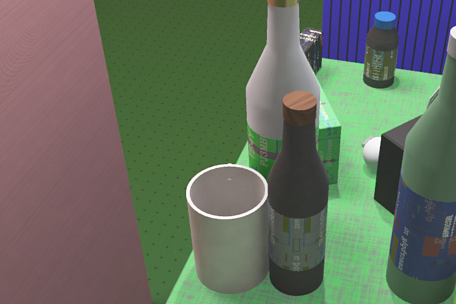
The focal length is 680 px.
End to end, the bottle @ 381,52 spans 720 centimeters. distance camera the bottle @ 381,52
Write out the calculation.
720 centimeters can't be right, so I'll go by the picture.
Physical span ≈ 11.5 cm
Endpoints: (377, 88), (385, 11)
Span in the image = √((385 - 377)² + (88 - 11)²) = 77 px
Depth = focal length · physical span / span in the image = 680 · 11.5 / 77 = 101.6 cm
